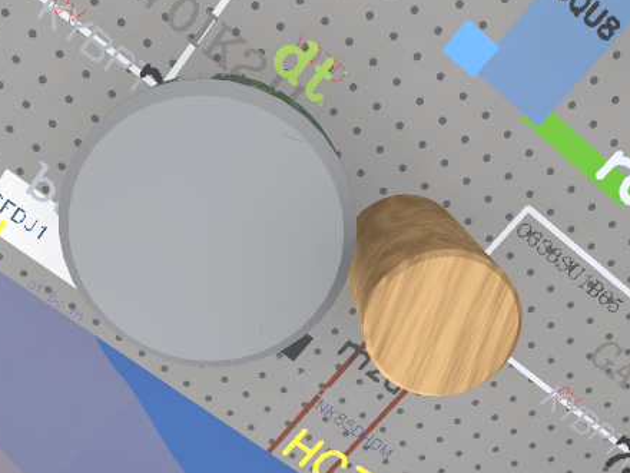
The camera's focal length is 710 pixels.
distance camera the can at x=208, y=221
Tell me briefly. 19.7 cm from the camera.
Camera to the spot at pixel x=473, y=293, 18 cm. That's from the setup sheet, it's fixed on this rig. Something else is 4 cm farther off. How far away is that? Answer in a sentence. That comes to 22 cm.
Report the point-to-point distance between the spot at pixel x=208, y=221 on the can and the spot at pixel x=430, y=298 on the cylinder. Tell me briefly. 6.6 cm
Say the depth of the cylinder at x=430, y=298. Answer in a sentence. The depth is 18 cm.
